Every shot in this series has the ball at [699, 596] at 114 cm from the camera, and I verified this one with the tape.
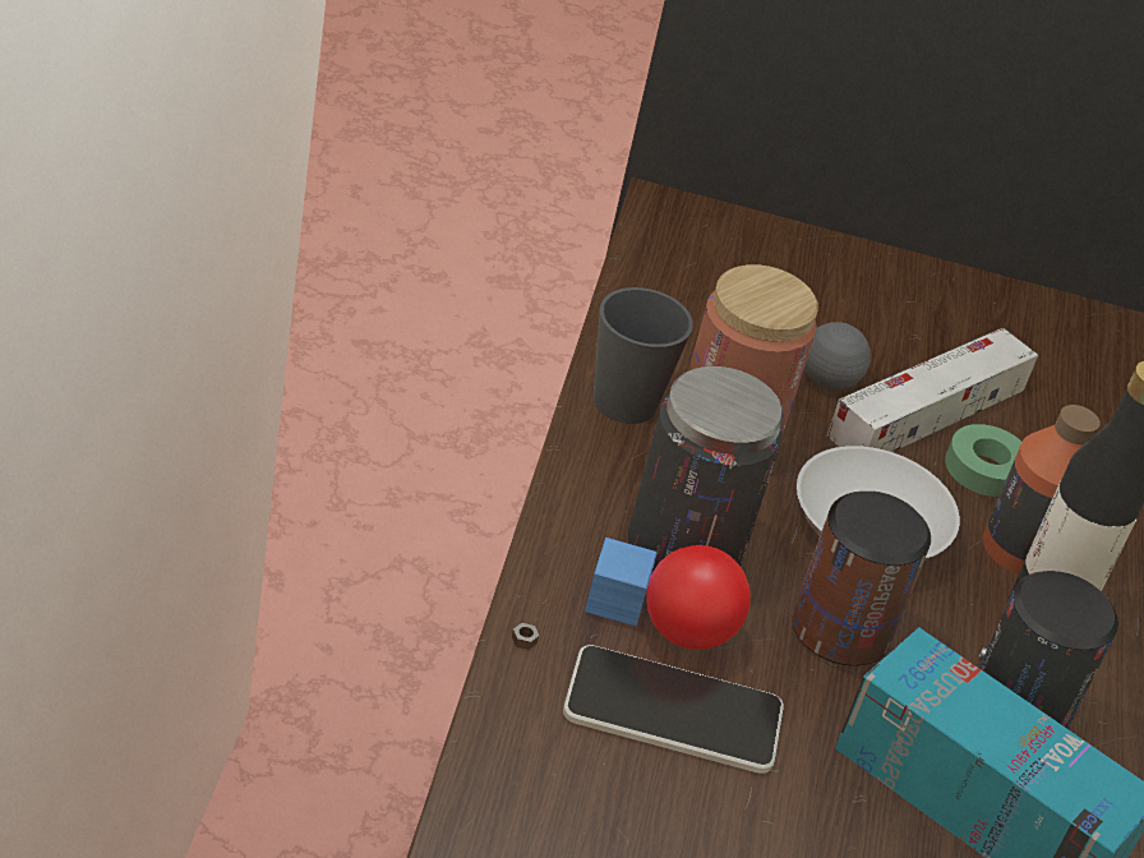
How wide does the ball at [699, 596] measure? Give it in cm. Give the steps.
Distance = 114.0 cm (your figure)
Opposite edges: (662, 561), (735, 634)
Size in the image = √((735 - 662)² + (634 - 561)²) = 103 px
Focal length ≈ 2070 px
Real size = distance × size in the image / focal length = 114.0 × 103 / 2070 = 5.7 cm
